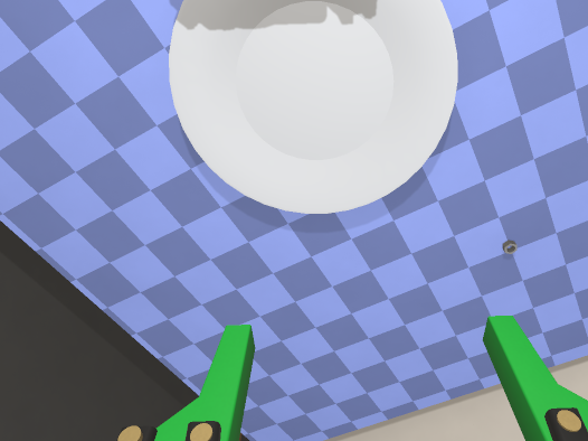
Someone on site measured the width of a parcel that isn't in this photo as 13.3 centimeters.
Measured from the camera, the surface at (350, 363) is 53.6 centimeters away.
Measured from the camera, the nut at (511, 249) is 41.9 centimeters away.
